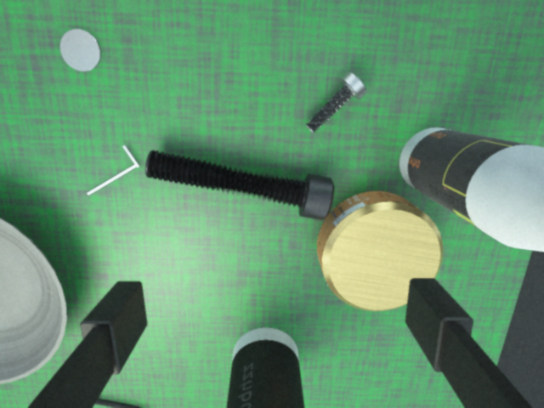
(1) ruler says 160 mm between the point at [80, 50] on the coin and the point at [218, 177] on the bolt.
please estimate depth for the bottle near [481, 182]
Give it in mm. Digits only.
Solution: 207
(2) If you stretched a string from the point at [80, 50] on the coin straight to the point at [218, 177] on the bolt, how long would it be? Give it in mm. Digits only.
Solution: 160
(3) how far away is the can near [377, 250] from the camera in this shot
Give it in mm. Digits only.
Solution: 306
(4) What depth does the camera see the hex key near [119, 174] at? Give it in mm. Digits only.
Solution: 324
